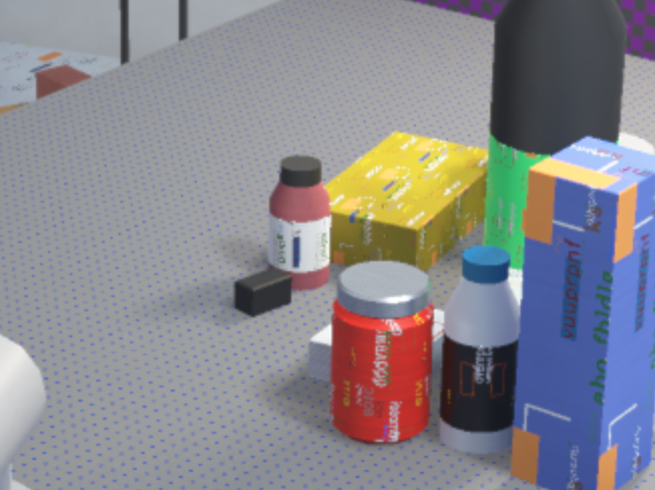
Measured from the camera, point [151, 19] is 461 centimetres away.
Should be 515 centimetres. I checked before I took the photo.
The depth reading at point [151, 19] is 515 centimetres.
